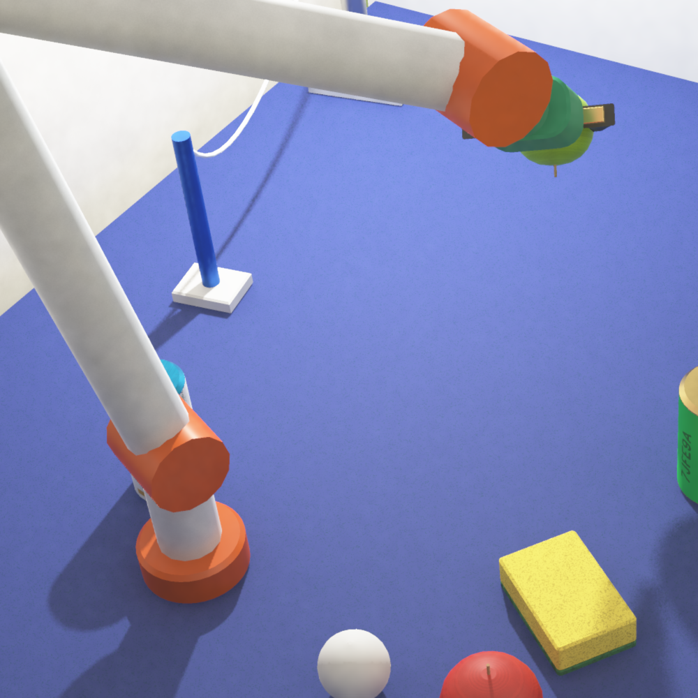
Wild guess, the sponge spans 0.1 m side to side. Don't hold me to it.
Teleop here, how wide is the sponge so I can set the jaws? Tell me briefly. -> 0.07 m
